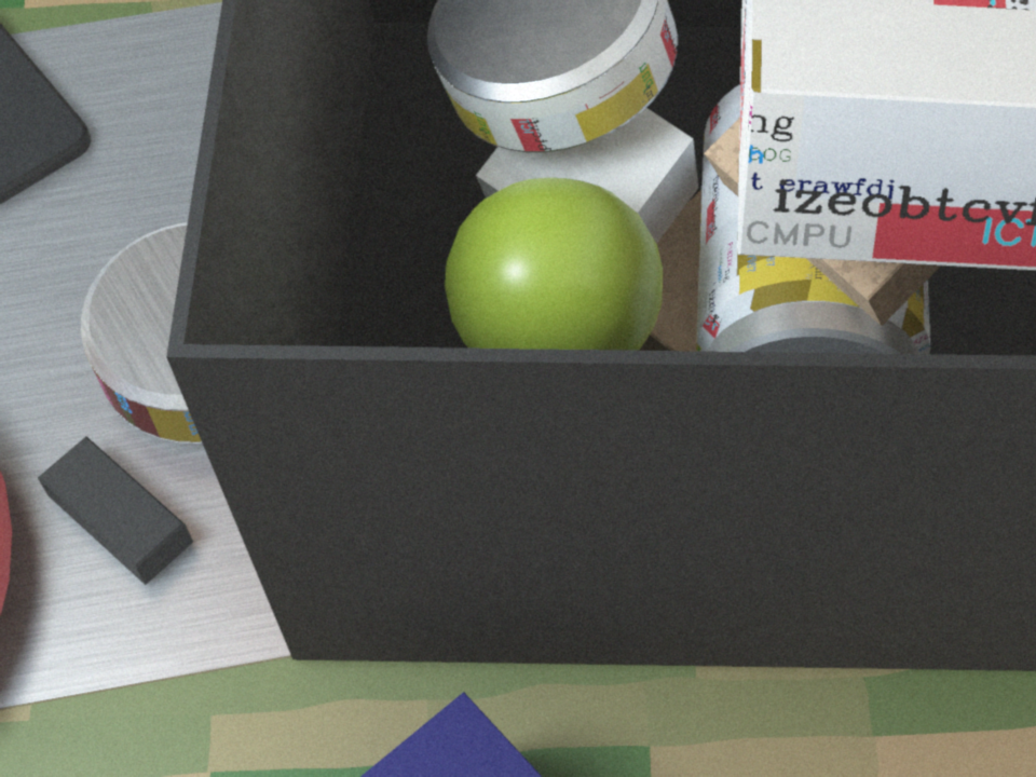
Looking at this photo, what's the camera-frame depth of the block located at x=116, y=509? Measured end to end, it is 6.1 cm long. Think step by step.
Actual span = 6.1 cm (given)
Edges: (61, 459), (171, 560)
Apparent span = sqrt((171 - 61)^2 + (560 - 459)^2) = 149 px
Focal length: about 2170 px
Depth = focal length * actual span / apparent span = 2170 * 6.1 / 149 = 88.8 cm
